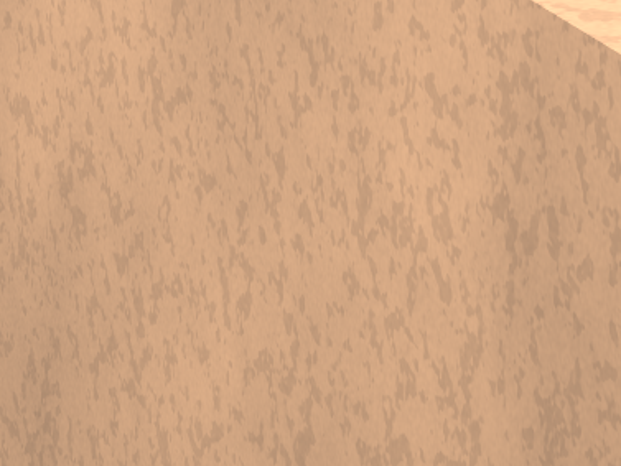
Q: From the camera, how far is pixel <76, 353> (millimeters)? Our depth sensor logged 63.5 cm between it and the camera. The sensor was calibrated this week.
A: 635
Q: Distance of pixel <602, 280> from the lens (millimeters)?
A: 463
